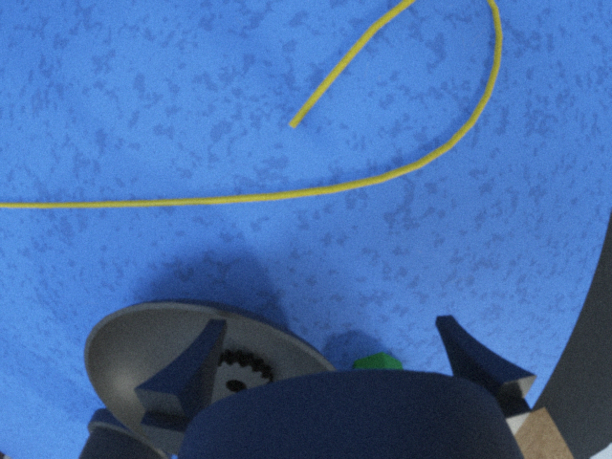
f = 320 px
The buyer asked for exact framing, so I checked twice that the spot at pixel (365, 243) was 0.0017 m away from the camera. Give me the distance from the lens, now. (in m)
About 0.155 m, going by the photo. Is 0.0017 m a typo?

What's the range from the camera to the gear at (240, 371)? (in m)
0.171 m.

